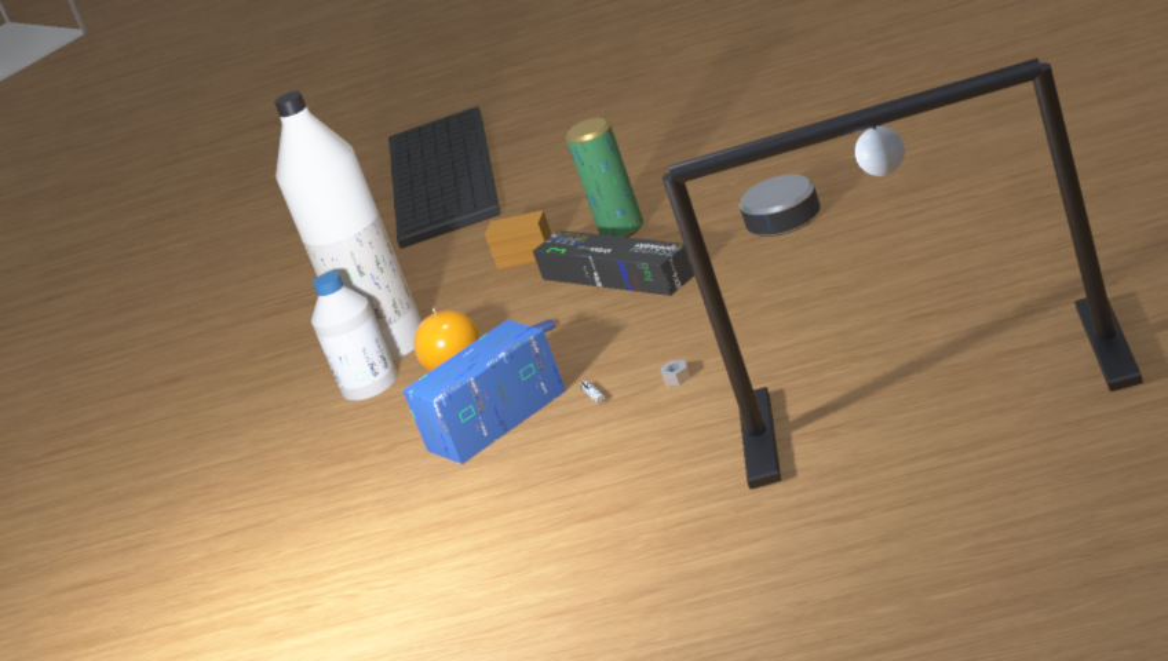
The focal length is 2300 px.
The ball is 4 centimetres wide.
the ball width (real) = 4 centimetres
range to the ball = 192 centimetres
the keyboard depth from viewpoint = 283 centimetres
